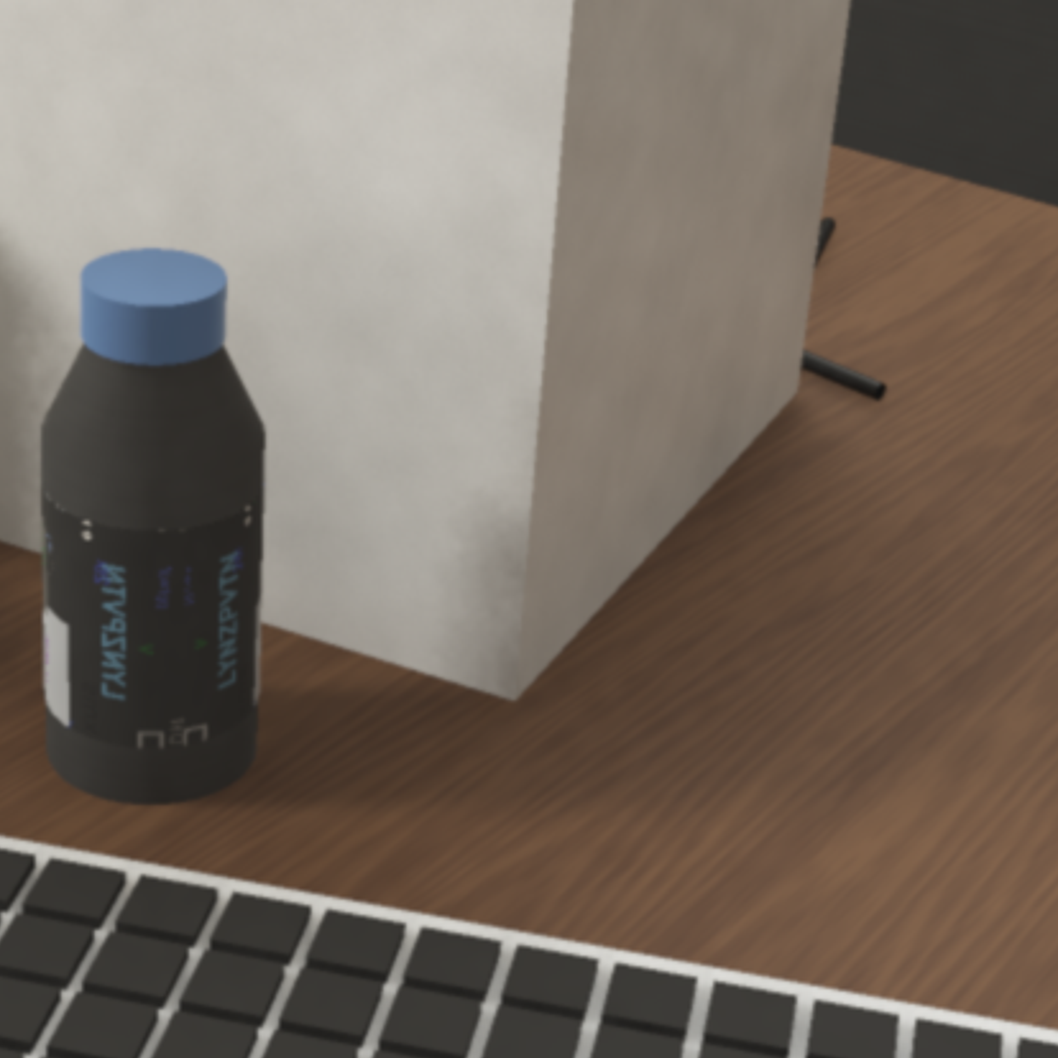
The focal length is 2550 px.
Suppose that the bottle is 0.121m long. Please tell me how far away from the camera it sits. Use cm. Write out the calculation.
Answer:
Actual span = 12.1 cm, as given
Edges: (153, 249), (153, 803)
Span in the image = 803 − 249 = 554 px
Depth = focal length × actual span / span in the image = 2550 × 12.1 / 554 = 55.7 cm
